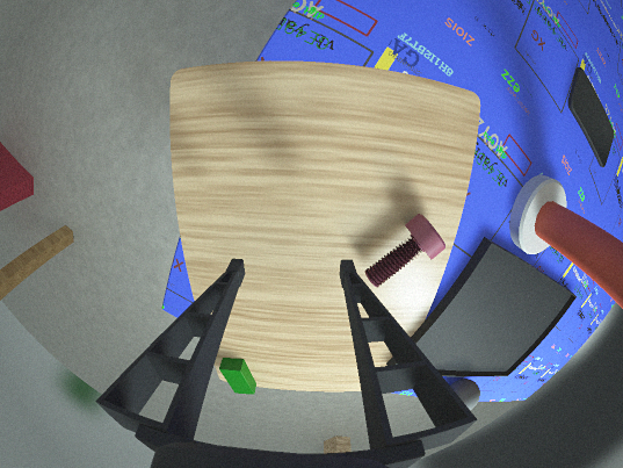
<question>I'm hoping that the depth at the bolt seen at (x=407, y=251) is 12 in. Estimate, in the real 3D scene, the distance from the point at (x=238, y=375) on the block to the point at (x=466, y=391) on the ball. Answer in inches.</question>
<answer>14.1 in</answer>
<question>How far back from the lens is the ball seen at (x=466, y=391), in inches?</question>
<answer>11.6 in</answer>
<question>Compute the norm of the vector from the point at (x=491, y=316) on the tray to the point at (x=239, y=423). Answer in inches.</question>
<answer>109.8 in</answer>
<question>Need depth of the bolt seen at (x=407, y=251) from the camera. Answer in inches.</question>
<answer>7.7 in</answer>
